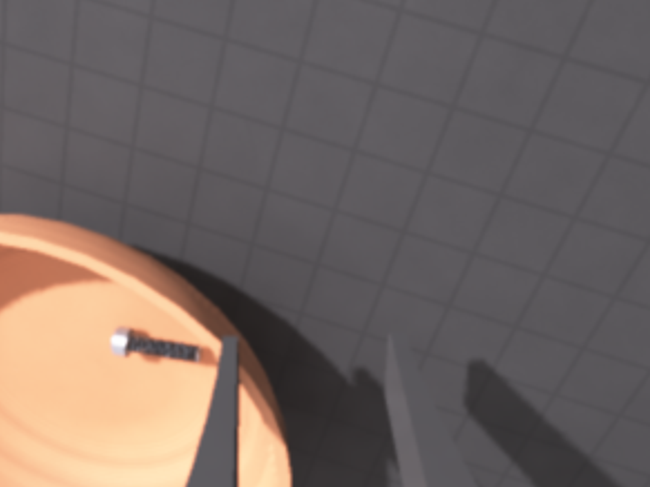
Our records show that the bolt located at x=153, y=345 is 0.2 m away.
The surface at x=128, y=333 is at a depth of 0.2 m.
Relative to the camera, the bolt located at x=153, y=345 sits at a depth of 0.2 m.
